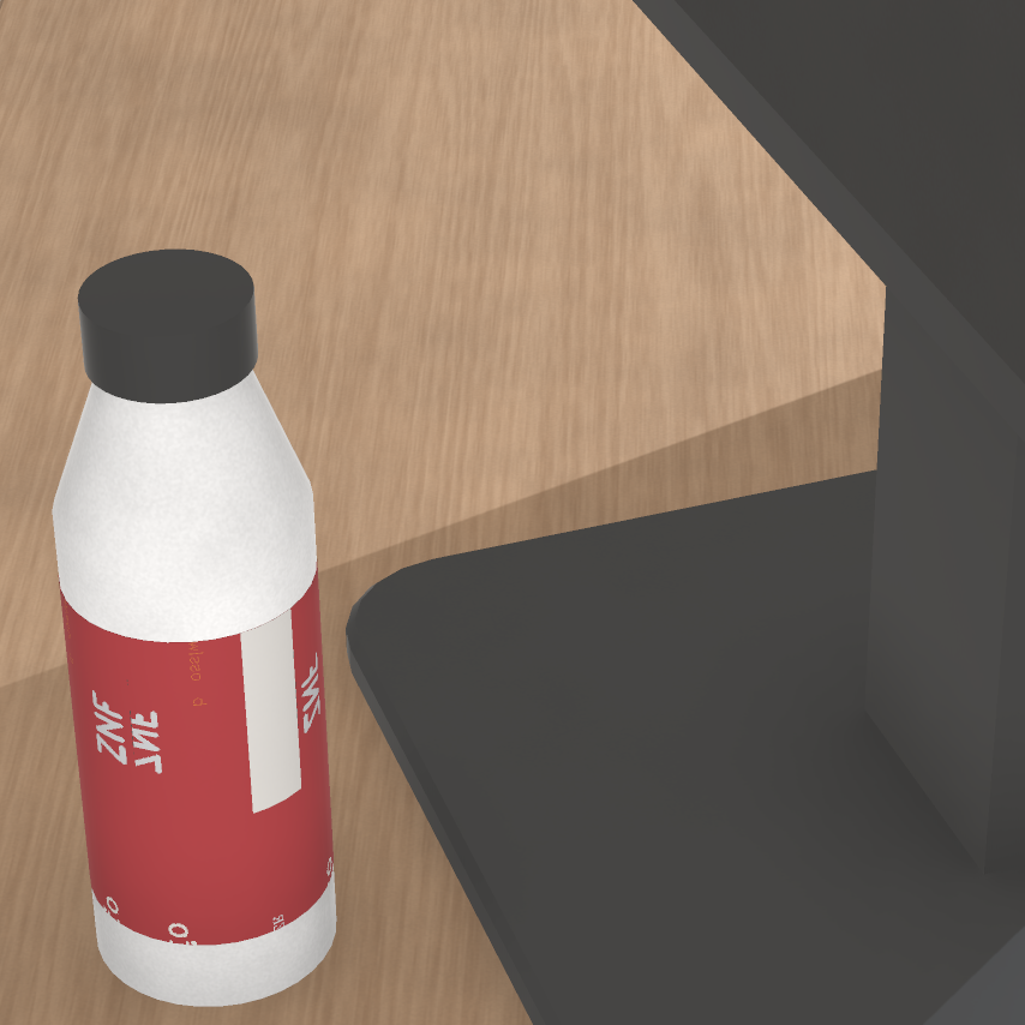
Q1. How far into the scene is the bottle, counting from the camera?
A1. 599 mm

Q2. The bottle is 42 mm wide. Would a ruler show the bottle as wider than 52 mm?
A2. no

